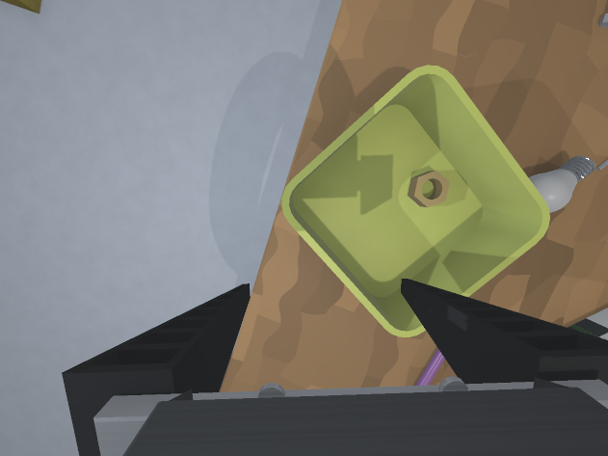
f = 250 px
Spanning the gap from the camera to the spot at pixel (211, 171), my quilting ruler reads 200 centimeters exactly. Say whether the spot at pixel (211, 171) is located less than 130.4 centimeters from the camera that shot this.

No

